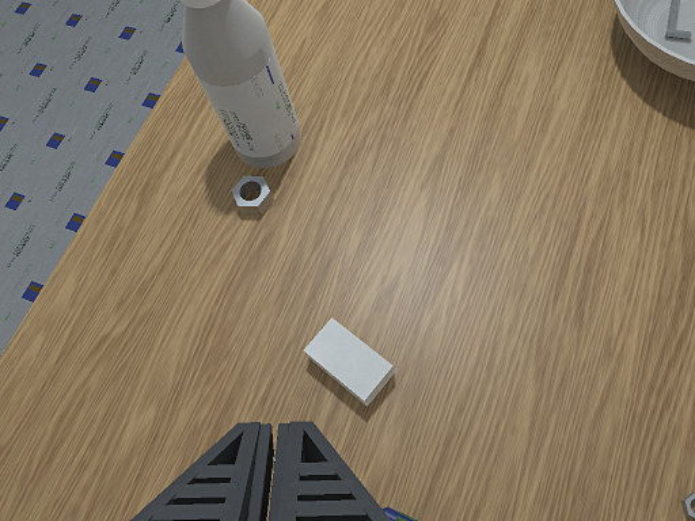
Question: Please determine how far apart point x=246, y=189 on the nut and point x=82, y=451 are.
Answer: The distance is about 212 mm.

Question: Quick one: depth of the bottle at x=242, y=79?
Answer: Depth: 375 mm.

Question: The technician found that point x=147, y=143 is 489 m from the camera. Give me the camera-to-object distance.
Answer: That 489 m doesn't fit this picture. I'd estimate 489 mm.

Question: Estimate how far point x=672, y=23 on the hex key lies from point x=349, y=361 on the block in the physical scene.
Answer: About 356 mm.

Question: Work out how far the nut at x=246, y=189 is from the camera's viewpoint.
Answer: Roughly 451 mm from the viewpoint.

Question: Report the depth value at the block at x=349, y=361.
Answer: About 374 mm from the camera.

